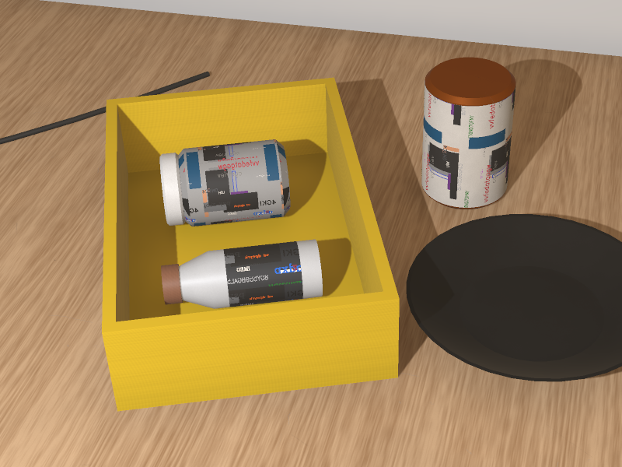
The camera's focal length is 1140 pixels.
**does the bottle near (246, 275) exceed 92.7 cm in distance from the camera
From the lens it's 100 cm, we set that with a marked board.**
Yes

